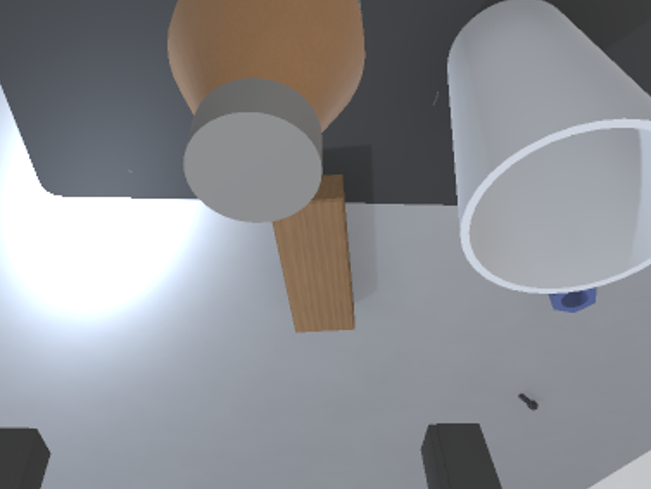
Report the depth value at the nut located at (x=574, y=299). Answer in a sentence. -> The nut located at (x=574, y=299) is at a depth of 15.8 inches.
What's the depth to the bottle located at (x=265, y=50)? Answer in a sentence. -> In camera coordinates, the bottle located at (x=265, y=50) has a depth of 5.2 inches.
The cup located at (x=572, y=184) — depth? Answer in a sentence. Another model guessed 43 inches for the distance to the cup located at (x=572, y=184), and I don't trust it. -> The distance between the lens and the cup located at (x=572, y=184) is 10.2 inches.
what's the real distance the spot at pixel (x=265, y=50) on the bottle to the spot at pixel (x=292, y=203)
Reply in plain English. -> Straight-line distance, the spot at pixel (x=265, y=50) on the bottle to the spot at pixel (x=292, y=203): 1.4 inches.
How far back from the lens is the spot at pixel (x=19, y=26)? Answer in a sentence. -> The range from the camera to the spot at pixel (x=19, y=26) is 10.5 inches.
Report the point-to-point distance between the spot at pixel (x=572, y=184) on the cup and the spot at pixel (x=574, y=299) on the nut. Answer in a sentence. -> A string stretched from the spot at pixel (x=572, y=184) on the cup to the spot at pixel (x=574, y=299) on the nut would measure 6.6 inches.
